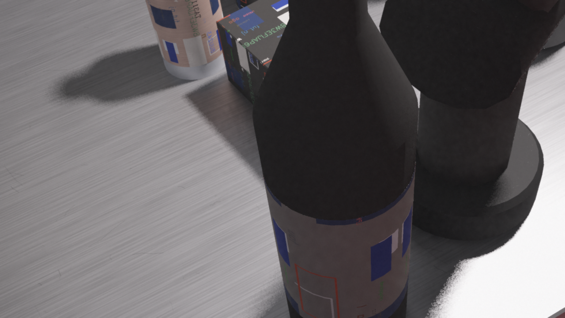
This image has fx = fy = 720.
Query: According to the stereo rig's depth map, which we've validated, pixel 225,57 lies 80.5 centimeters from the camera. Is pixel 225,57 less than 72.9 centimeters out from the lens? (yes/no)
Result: No
